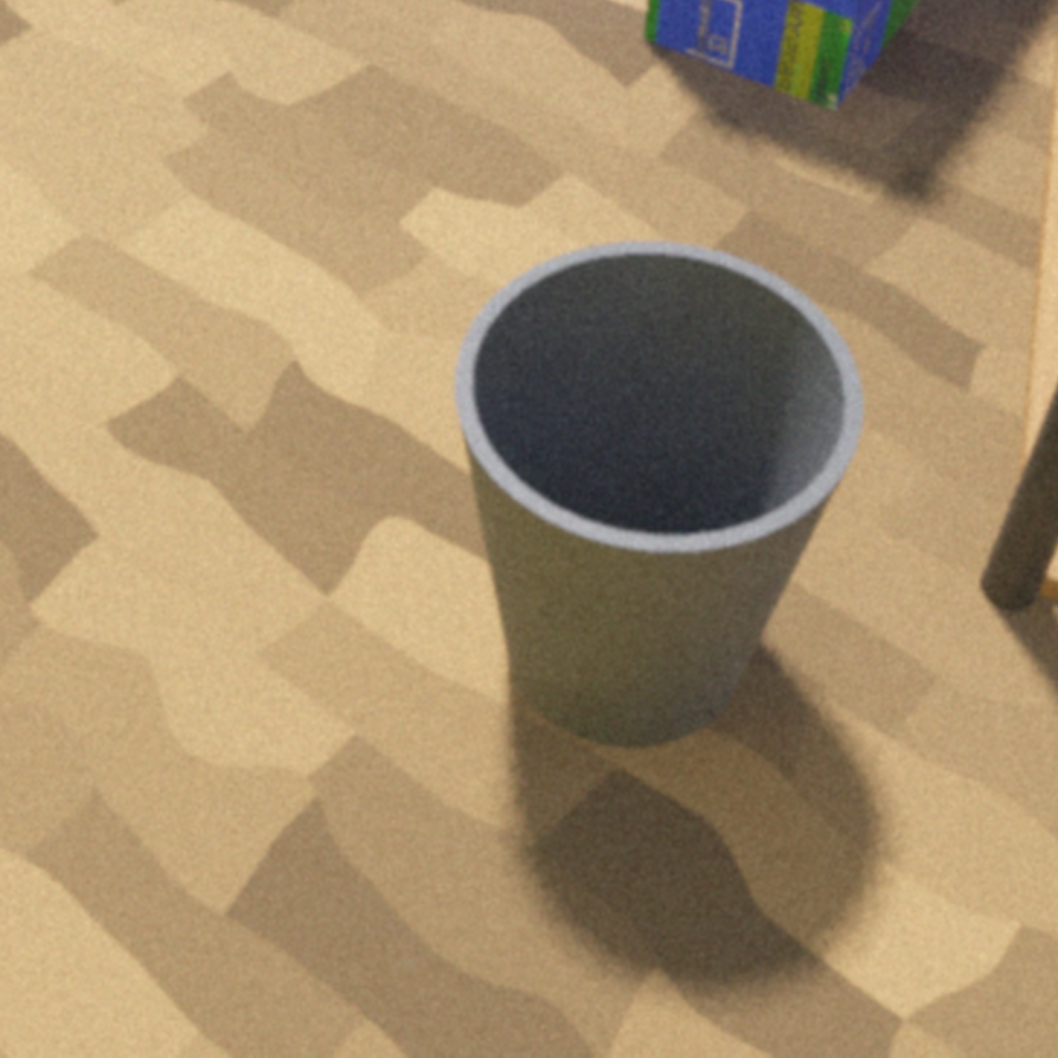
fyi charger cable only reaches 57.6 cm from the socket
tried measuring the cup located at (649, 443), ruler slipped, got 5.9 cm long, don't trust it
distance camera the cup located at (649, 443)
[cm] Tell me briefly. 35.6 centimetres or so.
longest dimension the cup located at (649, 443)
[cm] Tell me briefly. About 9.3 centimetres.
